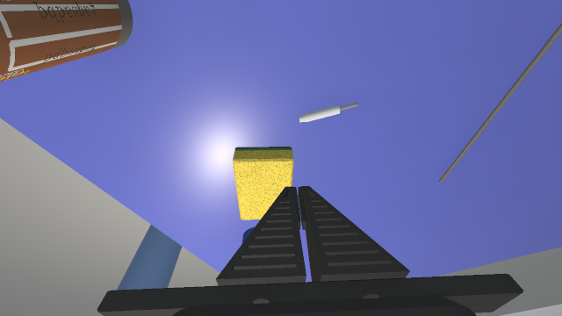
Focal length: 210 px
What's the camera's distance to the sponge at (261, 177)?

22 centimetres.

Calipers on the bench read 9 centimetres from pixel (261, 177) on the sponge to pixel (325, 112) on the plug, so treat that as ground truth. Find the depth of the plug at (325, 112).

19 centimetres.

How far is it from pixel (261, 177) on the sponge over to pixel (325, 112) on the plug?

9 centimetres.

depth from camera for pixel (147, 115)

19 centimetres.

